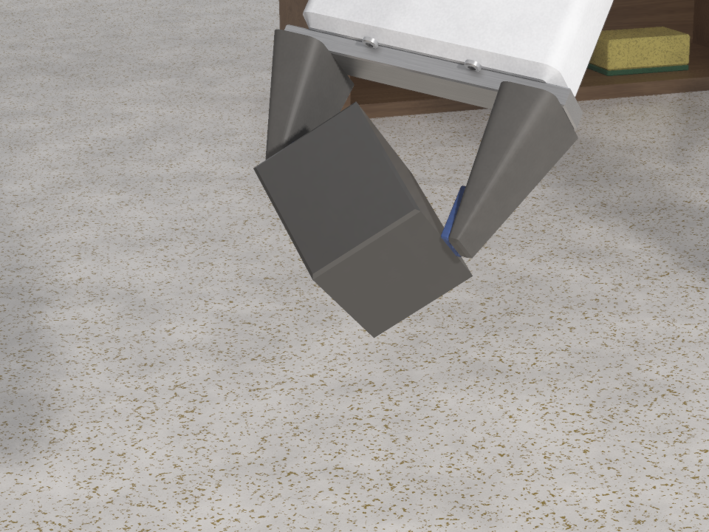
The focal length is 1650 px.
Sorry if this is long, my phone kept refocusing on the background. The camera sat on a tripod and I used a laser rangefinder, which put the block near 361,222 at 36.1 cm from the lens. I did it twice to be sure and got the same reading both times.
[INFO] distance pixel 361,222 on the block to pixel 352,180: 1 cm
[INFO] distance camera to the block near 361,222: 36.1 cm
